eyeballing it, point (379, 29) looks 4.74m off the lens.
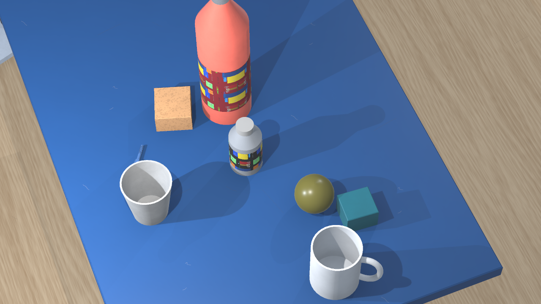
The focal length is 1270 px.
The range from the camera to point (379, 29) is 3.31m.
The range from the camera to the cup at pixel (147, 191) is 2.15m.
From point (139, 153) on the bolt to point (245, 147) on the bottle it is 0.2m.
